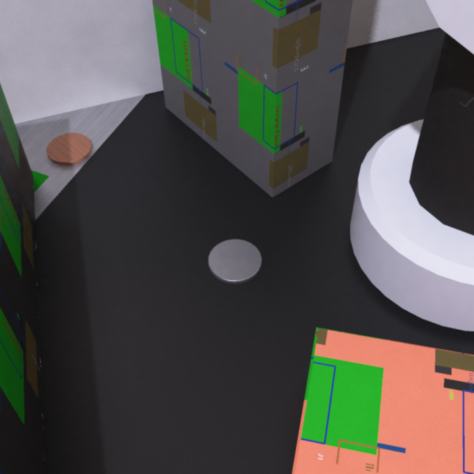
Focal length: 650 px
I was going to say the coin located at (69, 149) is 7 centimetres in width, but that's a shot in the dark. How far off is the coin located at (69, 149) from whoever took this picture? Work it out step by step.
Actual span ≈ 2.1 cm
Endpoints: (47, 149), (91, 149)
Span in the image = 91 − 47 = 44 px
Distance from the camera = focal length × actual span ÷ span in the image = 650 × 2.1 ÷ 44 = 31.0 cm
